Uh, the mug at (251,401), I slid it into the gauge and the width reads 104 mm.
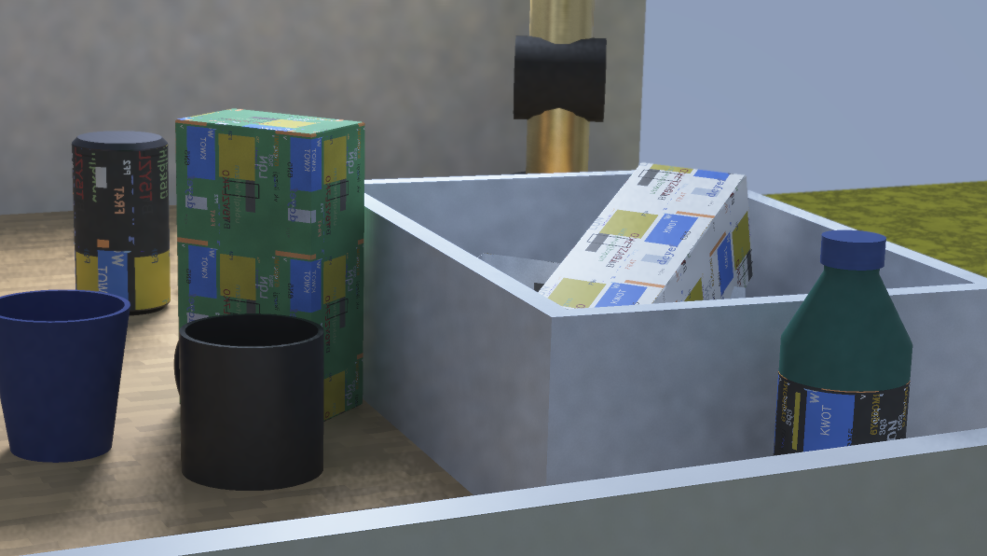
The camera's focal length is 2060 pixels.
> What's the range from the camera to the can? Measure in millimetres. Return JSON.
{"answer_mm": 1983}
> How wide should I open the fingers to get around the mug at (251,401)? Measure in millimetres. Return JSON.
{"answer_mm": 104}
